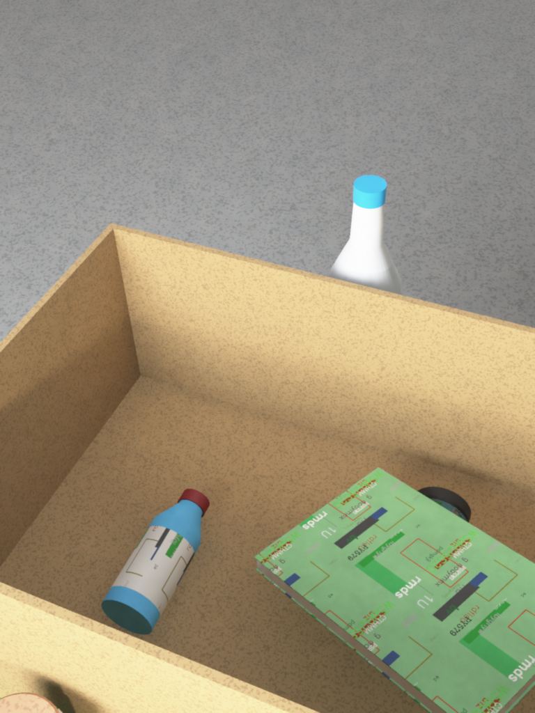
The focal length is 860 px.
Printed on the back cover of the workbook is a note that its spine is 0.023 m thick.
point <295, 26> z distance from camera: 3.392 m
